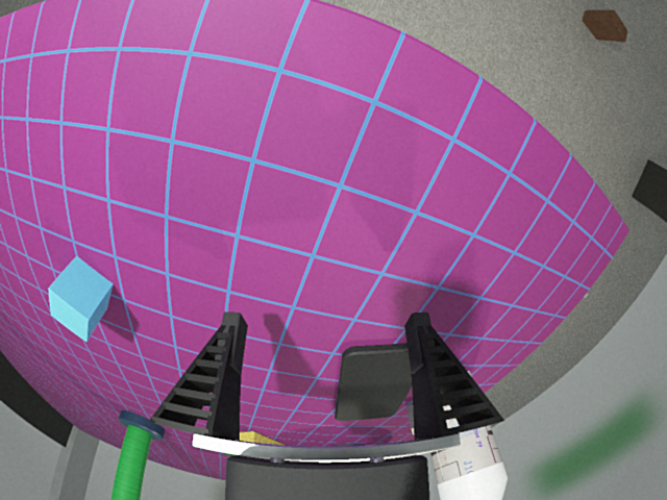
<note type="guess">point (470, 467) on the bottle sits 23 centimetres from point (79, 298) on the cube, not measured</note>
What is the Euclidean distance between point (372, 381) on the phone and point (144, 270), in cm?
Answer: 19.8 centimeters
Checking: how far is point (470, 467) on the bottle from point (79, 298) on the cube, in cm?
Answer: 31.8 centimeters
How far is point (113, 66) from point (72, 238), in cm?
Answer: 12 centimeters
